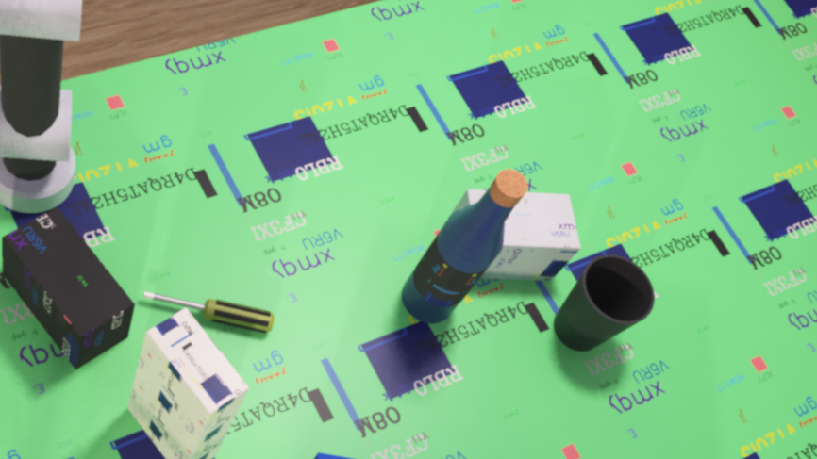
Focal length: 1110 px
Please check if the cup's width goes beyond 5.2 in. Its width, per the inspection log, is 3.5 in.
No.

